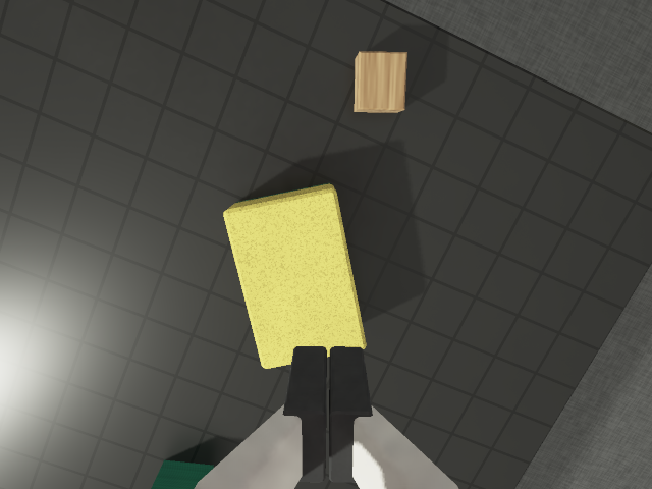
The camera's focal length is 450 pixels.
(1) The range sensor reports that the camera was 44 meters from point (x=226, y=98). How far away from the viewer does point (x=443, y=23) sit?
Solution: 0.964 meters
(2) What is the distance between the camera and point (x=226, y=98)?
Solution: About 0.267 meters, going by the photo. Is 44 meters a typo?
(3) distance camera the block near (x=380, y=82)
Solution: 0.245 meters
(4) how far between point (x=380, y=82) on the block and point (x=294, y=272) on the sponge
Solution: 0.115 meters
